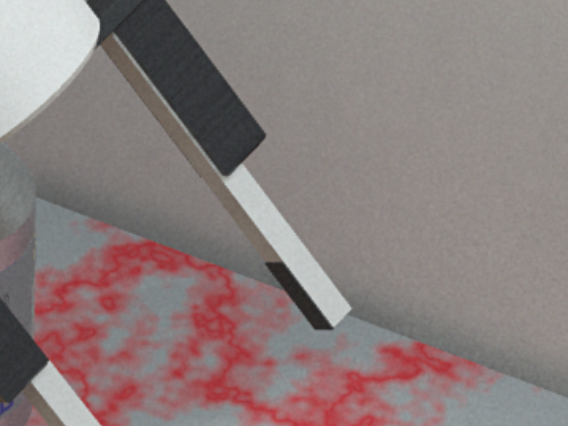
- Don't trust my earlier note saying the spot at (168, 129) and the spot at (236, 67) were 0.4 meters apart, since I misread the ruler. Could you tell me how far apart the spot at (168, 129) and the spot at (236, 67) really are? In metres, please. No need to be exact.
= 0.3
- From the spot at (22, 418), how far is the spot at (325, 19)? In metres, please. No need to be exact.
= 0.2
